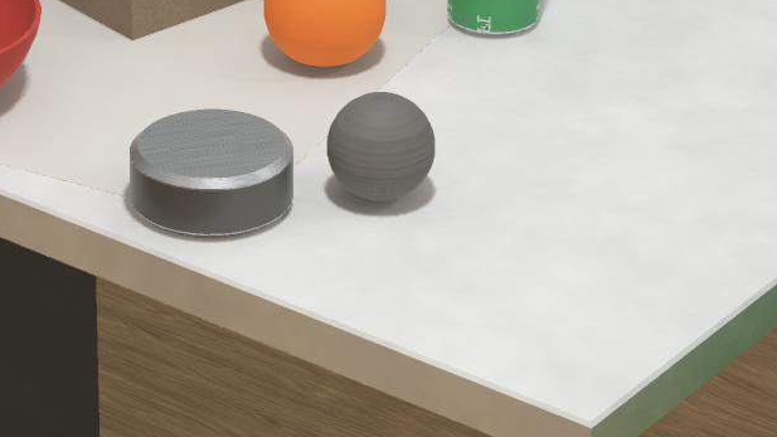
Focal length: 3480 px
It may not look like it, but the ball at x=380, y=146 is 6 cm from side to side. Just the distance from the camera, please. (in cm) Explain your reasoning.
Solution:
Physical size = 6.0 cm, as given
Edge pixels: (332, 170), (428, 123)
Size in the image = sqrt((428 - 332)**2 + (170 - 123)**2) = 107 px
Depth = focal length * physical size / size in the image = 3480 * 6.0 / 107 = 195.1 cm
